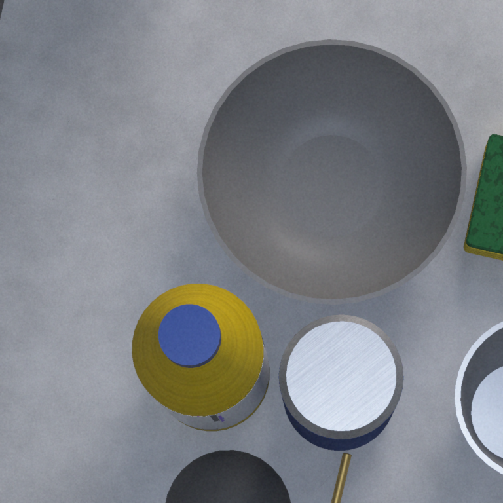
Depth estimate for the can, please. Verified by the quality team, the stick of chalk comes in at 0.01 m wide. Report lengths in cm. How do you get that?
True size ≈ 6.6 cm
Edge pixels: (283, 353), (394, 409)
Size in the image = √((394 - 283)² + (409 - 353)²) = 124 px
Focal length ≈ 2010 px
Distance = focal length · true size / size in the image = 2010 · 6.6 / 124 = 107.0 cm
